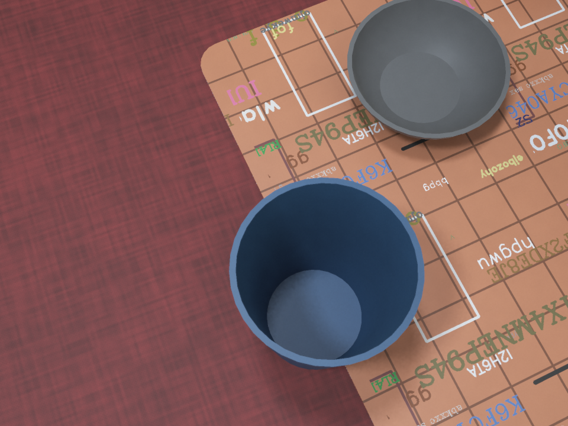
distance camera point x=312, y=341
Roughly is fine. 43 cm
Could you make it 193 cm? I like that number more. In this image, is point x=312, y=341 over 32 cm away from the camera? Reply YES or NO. YES
